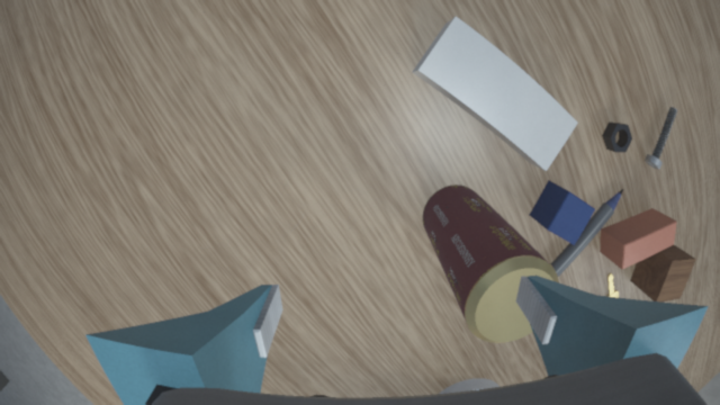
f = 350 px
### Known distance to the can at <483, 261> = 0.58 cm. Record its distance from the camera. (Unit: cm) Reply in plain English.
I think there's been a mix-up: it looks like 16 cm, not 0.58 cm.

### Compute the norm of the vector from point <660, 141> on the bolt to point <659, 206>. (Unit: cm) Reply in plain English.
My estimate is 8 cm.

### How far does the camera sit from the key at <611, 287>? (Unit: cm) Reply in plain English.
It's about 30.7 cm away.

